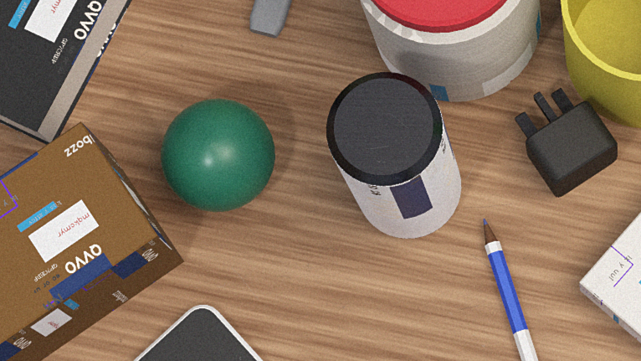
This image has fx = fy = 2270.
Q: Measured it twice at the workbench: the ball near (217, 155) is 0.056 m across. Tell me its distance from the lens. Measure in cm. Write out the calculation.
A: Real size ~ 5.6 cm (as stated)
Edges: (161, 154), (274, 154)
Apparent size = 274 - 161 = 113 px
Distance = focal length * real size / apparent size = 2270 * 5.6 / 113 = 112.5 cm
